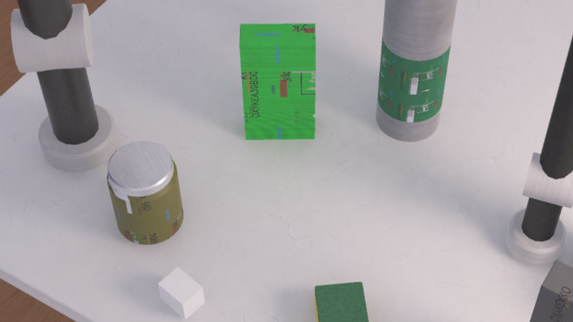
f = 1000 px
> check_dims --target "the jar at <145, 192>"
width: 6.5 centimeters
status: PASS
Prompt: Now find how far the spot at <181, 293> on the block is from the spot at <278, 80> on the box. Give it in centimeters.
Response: 23.9 centimeters.

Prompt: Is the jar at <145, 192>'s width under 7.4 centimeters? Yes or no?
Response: Yes.

